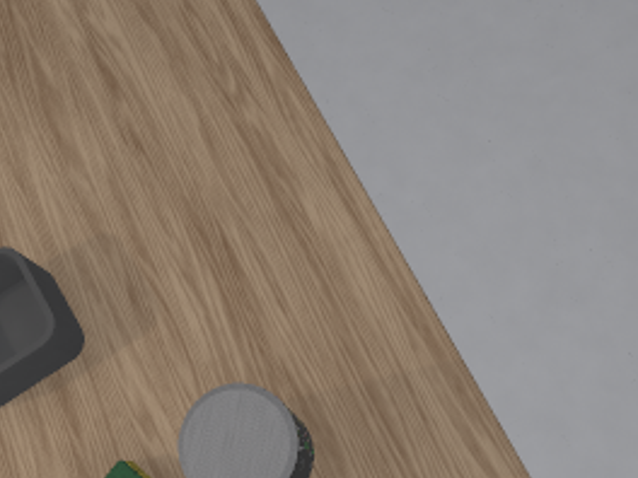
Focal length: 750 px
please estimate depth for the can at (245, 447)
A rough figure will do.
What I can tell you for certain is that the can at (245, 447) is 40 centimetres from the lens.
40 centimetres
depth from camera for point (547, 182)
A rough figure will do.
157 centimetres
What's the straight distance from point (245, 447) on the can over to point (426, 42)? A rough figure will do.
142 centimetres
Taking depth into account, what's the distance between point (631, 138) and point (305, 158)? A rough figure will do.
119 centimetres
